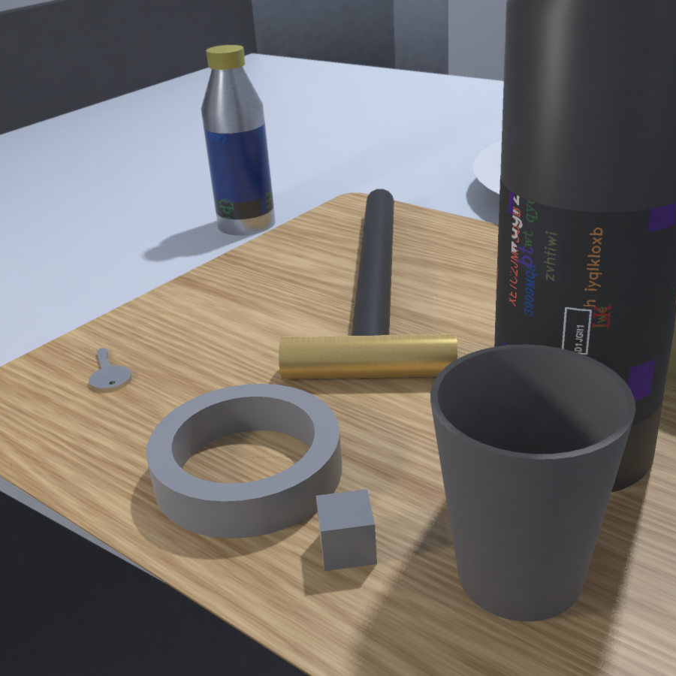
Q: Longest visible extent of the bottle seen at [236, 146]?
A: About 157mm
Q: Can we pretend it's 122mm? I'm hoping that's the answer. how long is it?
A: About 157mm
